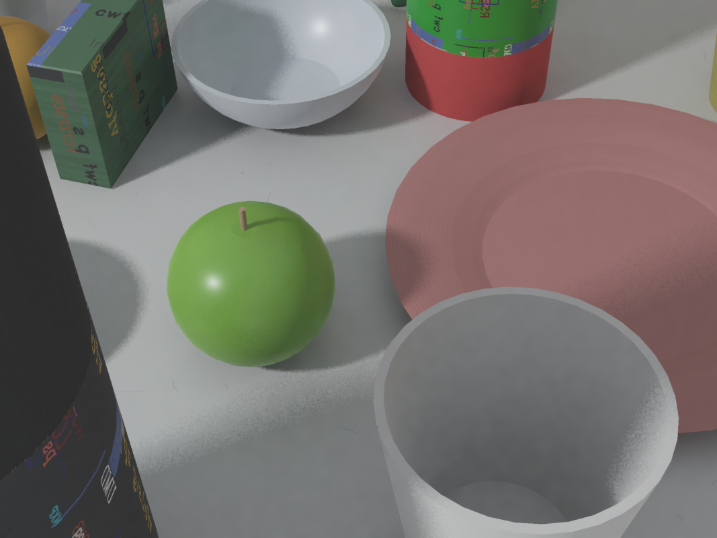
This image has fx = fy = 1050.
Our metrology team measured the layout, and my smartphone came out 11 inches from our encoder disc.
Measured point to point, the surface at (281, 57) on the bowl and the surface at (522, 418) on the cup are 11.3 inches apart.
